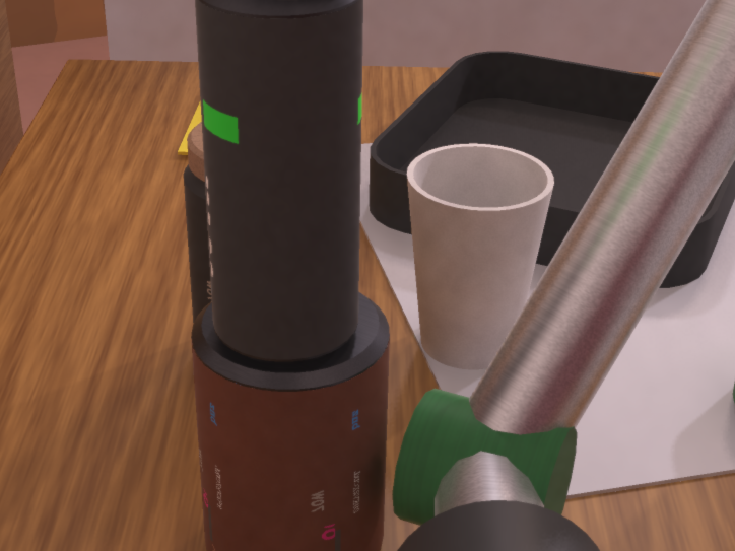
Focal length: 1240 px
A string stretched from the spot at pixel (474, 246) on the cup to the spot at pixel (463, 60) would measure 0.328 m.
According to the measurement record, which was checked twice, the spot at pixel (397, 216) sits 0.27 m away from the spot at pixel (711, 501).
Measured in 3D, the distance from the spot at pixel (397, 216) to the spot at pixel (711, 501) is 0.27 m.
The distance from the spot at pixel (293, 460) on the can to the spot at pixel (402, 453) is 0.041 m.
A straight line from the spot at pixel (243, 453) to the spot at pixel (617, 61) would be 0.813 m long.
